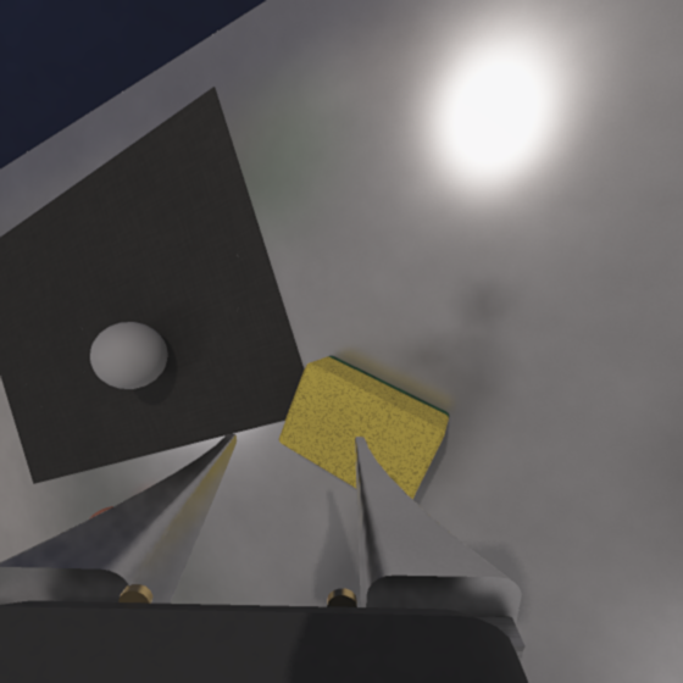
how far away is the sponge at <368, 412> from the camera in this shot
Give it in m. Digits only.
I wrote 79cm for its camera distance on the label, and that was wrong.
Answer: 0.213
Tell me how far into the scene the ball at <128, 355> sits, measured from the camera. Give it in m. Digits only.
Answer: 0.265
